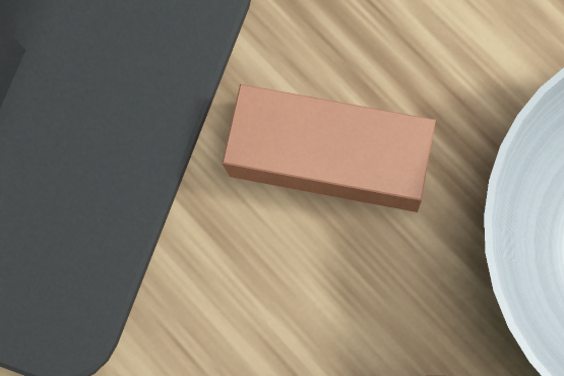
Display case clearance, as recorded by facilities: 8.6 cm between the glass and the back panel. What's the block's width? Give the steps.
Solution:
Distance ≈ 46.0 cm
Opposite edges: (319, 193), (336, 102)
Size in pixels = √((336 - 319)² + (193 - 102)²) = 93 px
Focal length ≈ 1030 px
Physical size = distance × size in pixels / focal length = 46.0 × 93 / 1030 = 4.2 cm
